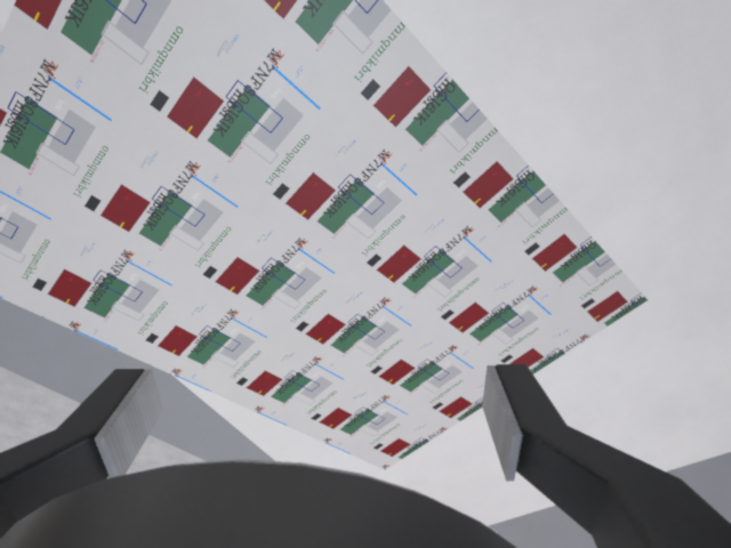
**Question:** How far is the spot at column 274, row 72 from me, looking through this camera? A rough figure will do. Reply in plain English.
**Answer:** In camera coordinates, the spot at column 274, row 72 has a depth of 16 cm.

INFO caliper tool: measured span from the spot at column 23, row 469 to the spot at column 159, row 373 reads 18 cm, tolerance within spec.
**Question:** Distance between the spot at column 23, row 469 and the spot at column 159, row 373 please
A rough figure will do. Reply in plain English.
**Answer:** Between the spot at column 23, row 469 and the spot at column 159, row 373, the distance is 18 cm.

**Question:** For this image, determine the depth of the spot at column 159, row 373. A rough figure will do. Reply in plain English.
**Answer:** Along the camera's viewing axis, the spot at column 159, row 373 is 25 cm out.

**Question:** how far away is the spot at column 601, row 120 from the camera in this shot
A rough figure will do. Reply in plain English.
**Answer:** Relative to the camera, the spot at column 601, row 120 sits at a depth of 19 cm.

